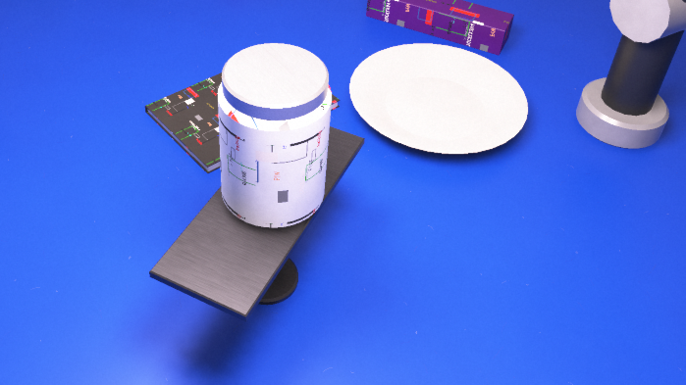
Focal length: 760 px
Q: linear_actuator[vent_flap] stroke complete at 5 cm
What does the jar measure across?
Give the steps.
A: Distance ≈ 55.8 cm
Opposite edges: (219, 135), (328, 135)
Size in the image = 328 - 219 = 109 px
Physical size = distance · size in the image / focal length = 55.8 · 109 / 760 = 8.0 cm
